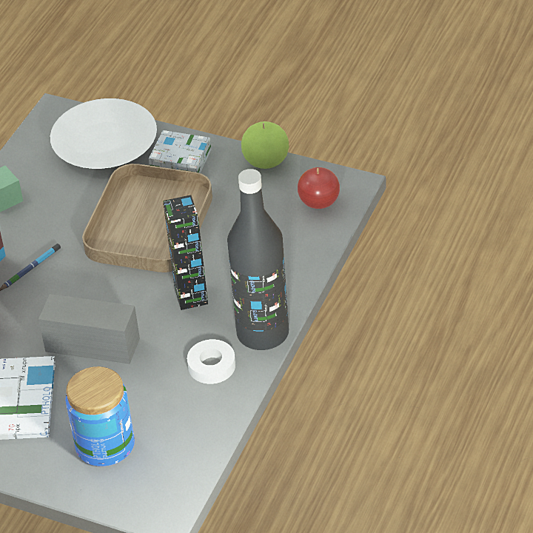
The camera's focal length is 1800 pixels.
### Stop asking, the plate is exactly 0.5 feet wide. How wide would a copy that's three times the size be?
1.5 feet

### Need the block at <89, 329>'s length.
~0.4 feet

